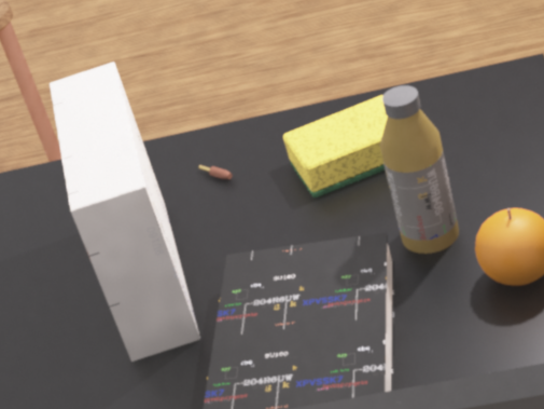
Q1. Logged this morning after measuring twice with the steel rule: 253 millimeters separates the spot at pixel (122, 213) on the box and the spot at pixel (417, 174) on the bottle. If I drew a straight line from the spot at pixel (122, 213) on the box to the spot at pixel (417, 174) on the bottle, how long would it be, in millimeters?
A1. 253 millimeters

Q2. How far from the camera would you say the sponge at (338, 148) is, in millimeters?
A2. 1344 millimeters

